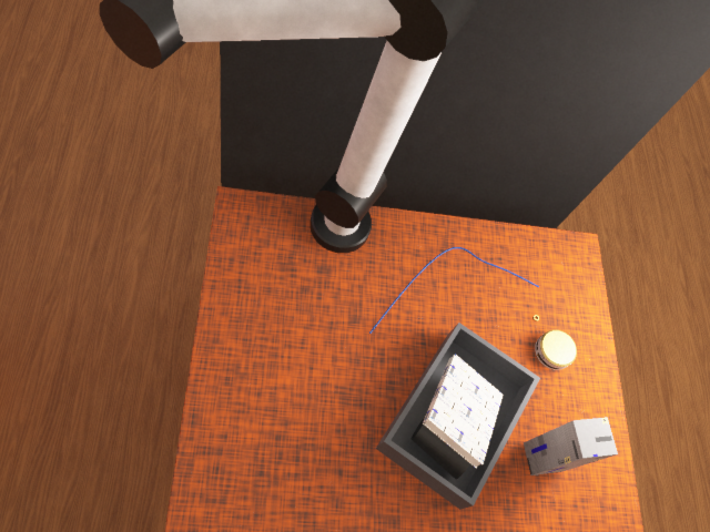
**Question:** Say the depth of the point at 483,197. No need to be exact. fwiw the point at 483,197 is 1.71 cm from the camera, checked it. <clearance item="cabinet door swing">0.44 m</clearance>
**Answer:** Roughly 1.71 m. The 1.71 cm figure must have the wrong number or unit.

